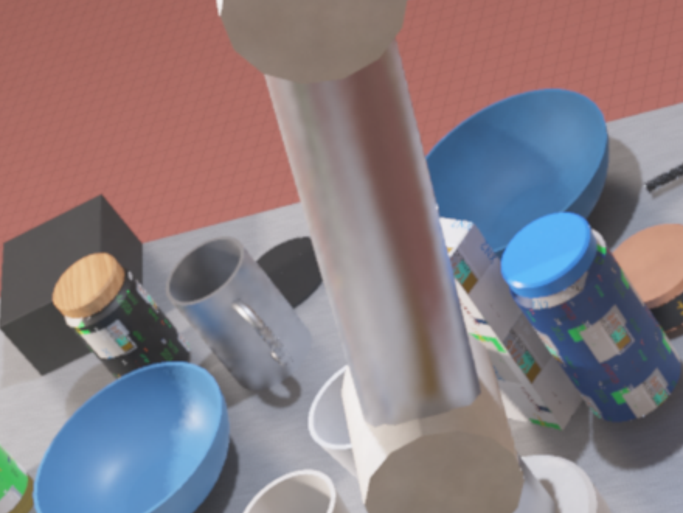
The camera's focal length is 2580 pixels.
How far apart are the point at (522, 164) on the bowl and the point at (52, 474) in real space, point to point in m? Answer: 0.45 m
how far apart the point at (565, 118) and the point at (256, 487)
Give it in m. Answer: 0.38 m
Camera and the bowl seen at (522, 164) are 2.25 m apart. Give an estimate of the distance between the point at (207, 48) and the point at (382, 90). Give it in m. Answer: 2.49 m
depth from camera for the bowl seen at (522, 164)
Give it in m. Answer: 2.25 m
